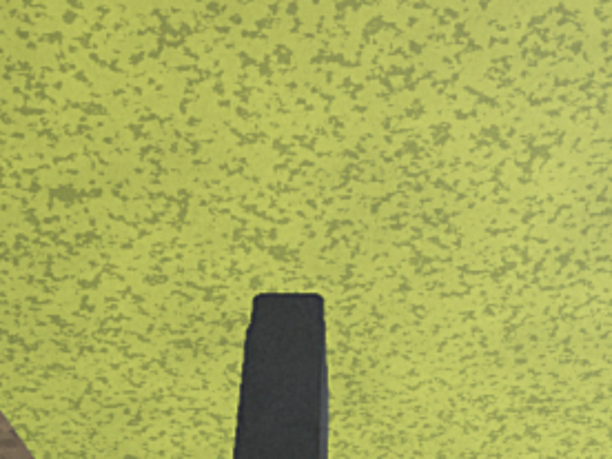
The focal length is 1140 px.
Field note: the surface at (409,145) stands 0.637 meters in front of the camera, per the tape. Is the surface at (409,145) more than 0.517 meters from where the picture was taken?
yes
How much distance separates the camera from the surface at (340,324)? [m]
0.77
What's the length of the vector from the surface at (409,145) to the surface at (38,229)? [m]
0.226
